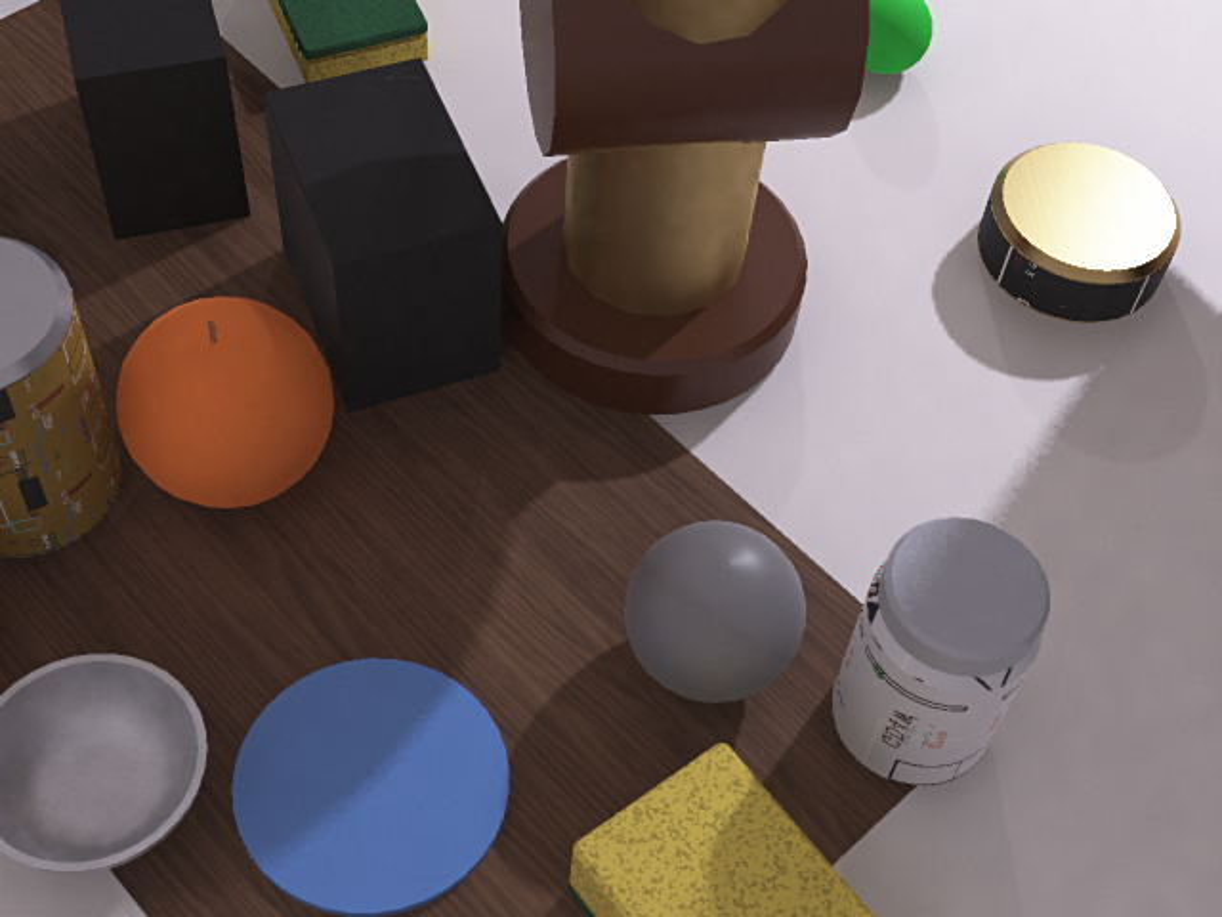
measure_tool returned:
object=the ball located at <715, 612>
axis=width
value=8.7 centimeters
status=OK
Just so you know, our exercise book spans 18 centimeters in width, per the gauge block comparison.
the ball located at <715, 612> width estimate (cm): 8.7
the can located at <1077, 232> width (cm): 11.1
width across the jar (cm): 7.6
